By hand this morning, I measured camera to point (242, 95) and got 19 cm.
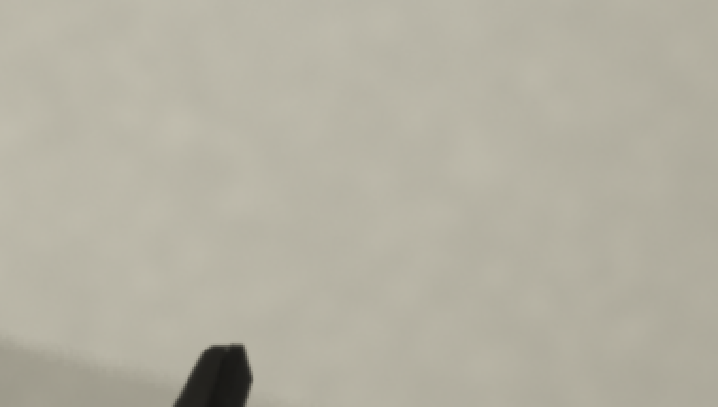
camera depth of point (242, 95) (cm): 19
